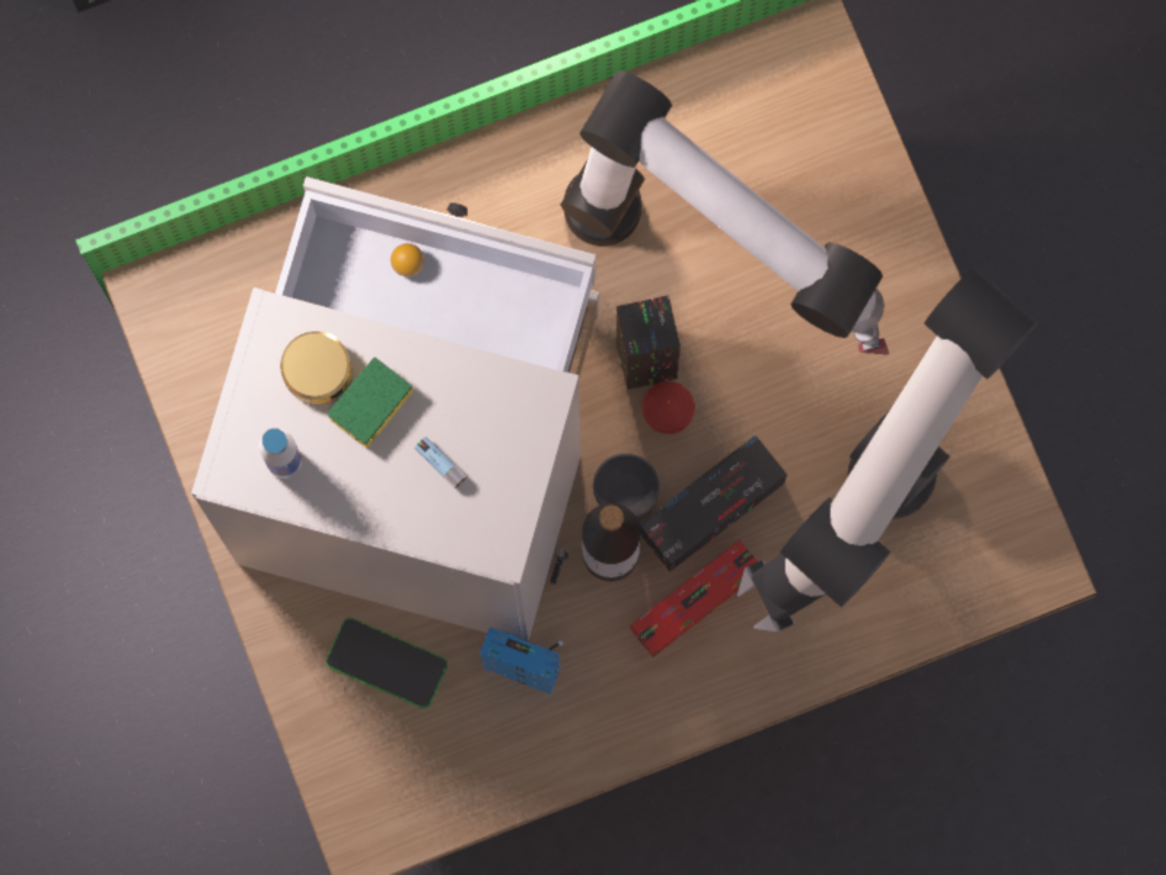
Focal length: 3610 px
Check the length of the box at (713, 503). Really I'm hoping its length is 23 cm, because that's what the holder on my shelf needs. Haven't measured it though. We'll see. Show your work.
Depth: about 483.1 cm
Opposite edges: (652, 549), (772, 457)
Span in the image = sqrt((772 - 652)^2 + (549 - 457)^2) = 151 px
True span = depth * span in the image / focal length = 483.1 * 151 / 3610 = 20.2 cm
